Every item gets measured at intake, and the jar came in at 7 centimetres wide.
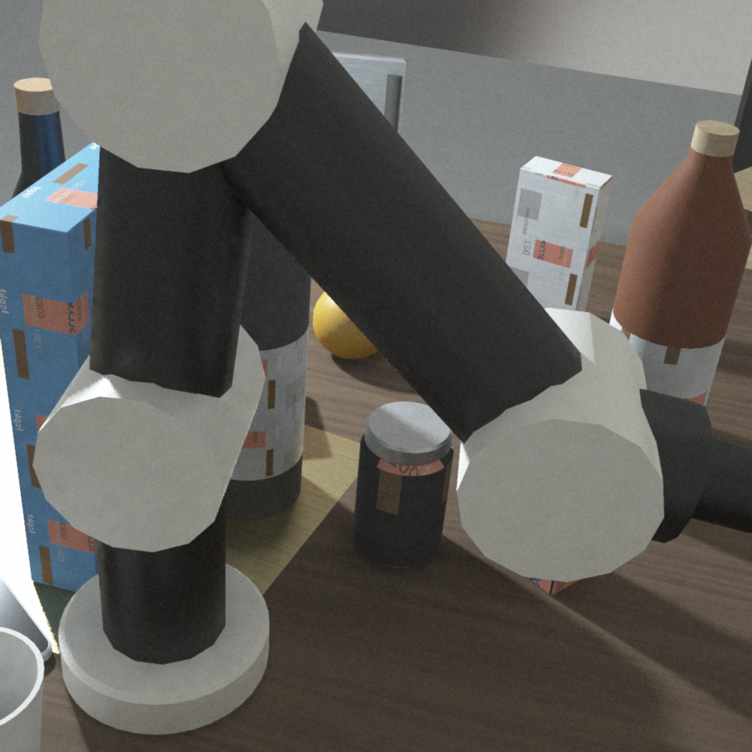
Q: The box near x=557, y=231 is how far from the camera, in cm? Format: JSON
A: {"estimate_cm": 114.7}
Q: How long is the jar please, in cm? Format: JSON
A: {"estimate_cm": 13.1}
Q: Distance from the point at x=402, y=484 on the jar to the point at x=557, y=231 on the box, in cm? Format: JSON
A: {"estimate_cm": 44.2}
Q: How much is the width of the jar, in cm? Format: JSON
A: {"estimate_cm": 7}
